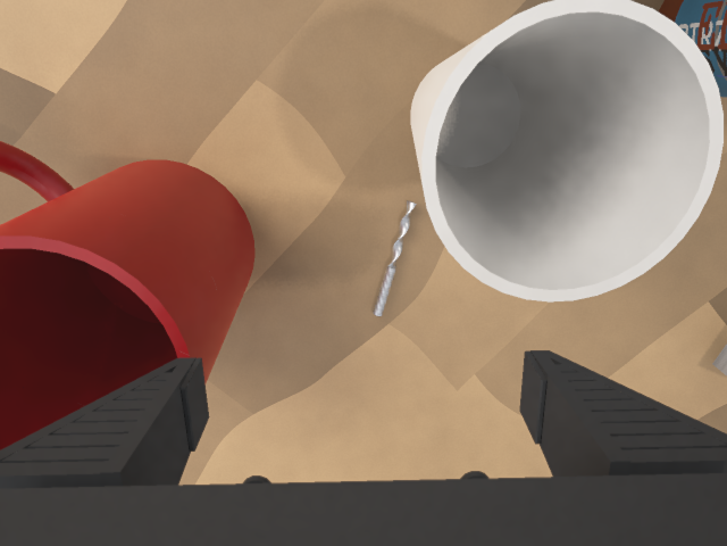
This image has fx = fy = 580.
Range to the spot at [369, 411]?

About 27.6 centimeters from the camera.

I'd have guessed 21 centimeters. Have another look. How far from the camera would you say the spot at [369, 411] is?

I'd estimate 27.6 centimeters.

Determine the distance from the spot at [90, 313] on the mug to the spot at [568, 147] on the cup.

It comes to 18.9 centimeters.

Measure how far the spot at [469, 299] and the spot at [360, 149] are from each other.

Estimated: 8.2 centimeters.

